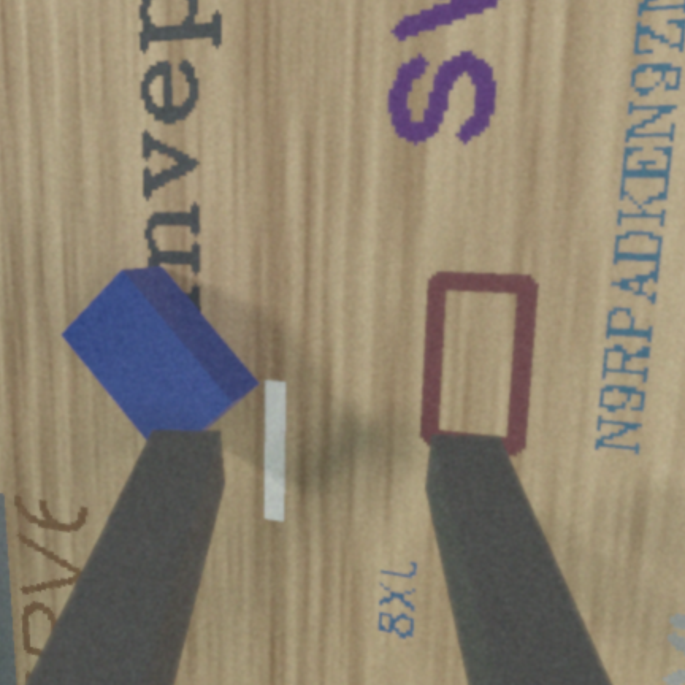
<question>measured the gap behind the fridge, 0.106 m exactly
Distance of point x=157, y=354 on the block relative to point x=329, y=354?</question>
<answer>0.034 m.</answer>
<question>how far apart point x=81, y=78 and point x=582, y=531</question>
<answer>0.141 m.</answer>
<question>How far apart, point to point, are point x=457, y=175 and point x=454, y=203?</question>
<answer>0.005 m.</answer>
